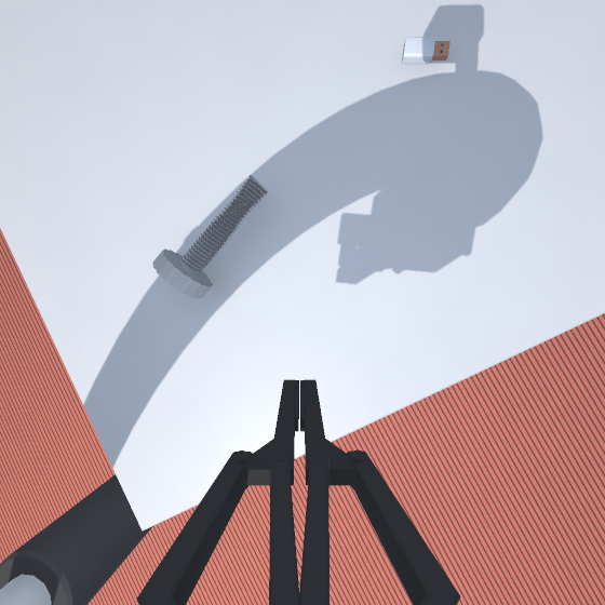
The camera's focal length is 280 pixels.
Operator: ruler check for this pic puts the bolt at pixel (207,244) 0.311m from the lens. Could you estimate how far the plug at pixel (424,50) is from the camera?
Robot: 0.305m.
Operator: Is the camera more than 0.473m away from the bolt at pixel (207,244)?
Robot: Nope.
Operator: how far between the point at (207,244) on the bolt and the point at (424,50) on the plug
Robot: 0.321m.
